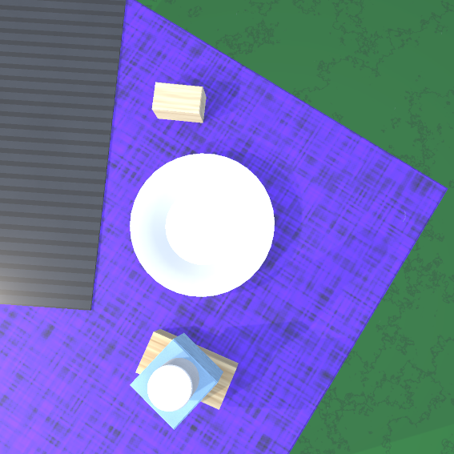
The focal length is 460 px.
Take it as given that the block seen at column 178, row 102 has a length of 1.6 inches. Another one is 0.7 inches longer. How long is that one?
2.3 inches
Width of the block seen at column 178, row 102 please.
1 inch
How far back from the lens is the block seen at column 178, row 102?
14.2 inches
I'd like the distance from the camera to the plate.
14.5 inches
